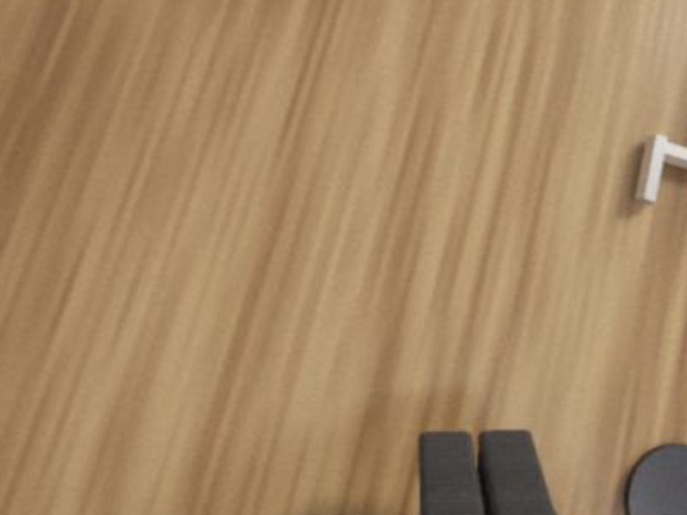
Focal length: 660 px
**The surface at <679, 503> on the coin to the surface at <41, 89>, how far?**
142 mm

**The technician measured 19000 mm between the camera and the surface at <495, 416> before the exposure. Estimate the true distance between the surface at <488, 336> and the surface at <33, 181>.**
89 mm

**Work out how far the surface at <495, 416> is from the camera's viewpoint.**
19000 mm can't be right. It looks like about 123 mm.

